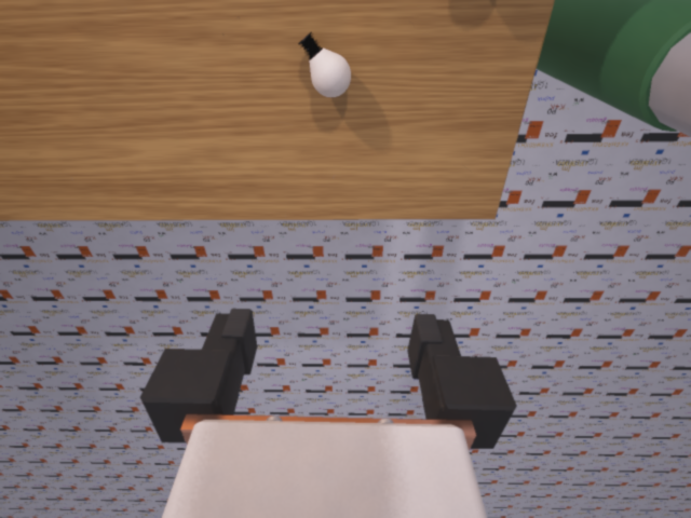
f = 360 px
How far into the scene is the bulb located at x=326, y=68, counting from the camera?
273 mm
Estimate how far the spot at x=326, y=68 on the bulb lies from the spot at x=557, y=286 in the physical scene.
1319 mm
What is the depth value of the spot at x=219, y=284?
1340 mm
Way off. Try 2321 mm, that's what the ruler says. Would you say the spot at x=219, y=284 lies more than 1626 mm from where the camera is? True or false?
True
